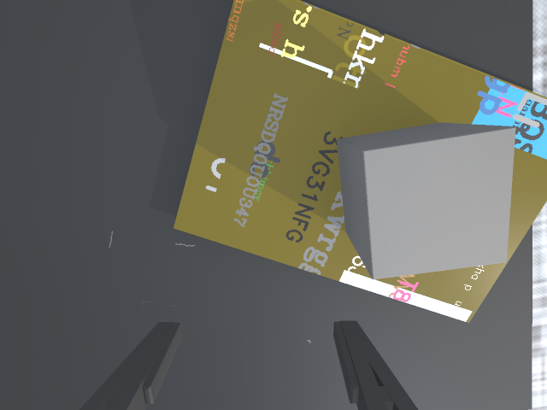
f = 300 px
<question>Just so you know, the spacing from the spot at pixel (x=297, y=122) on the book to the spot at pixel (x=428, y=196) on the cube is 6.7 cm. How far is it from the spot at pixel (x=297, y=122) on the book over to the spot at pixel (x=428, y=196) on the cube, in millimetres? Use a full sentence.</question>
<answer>From the spot at pixel (x=297, y=122) on the book to the spot at pixel (x=428, y=196) on the cube it is 67 millimetres.</answer>
